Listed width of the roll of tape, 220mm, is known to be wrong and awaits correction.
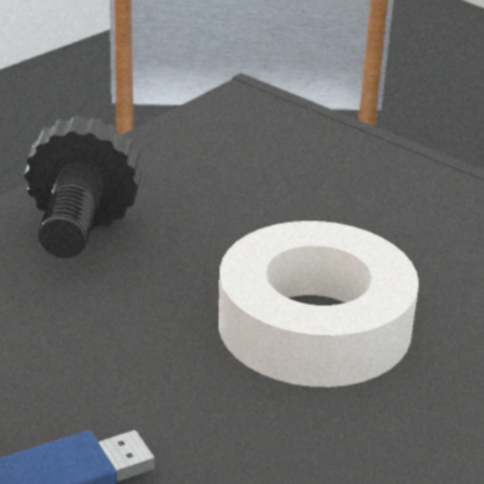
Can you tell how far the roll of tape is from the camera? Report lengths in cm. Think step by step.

Real size ≈ 5.7 cm
Endpoints: (219, 304), (414, 304)
Size in pixels = 414 - 219 = 195 px
Focal length ≈ 1300 px
Distance = focal length * real size / size in pixels = 1300 * 5.7 / 195 = 38.0 cm
